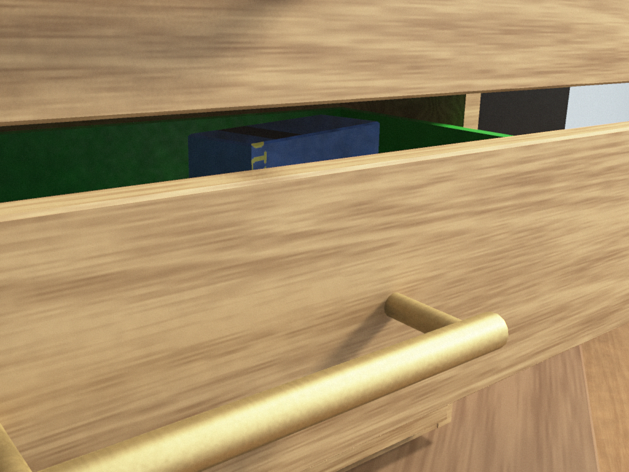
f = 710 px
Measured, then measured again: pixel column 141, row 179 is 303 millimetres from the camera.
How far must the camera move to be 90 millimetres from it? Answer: That would be 213 millimetres.
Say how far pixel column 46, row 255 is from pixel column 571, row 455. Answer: I get 300 millimetres.
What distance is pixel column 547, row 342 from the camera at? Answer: It's 224 millimetres away.
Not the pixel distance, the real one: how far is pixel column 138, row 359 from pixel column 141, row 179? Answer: I get 181 millimetres.
